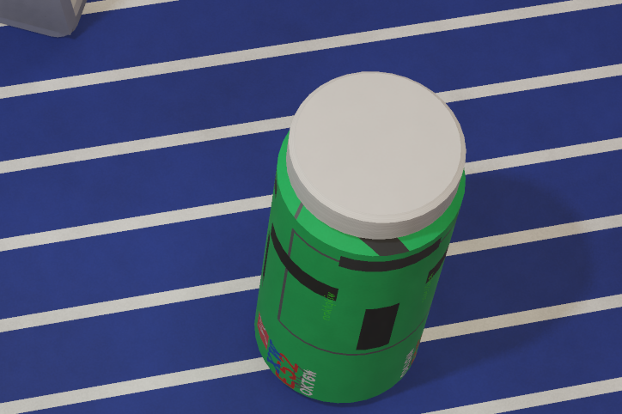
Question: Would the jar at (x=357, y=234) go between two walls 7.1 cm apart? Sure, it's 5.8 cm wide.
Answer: yes

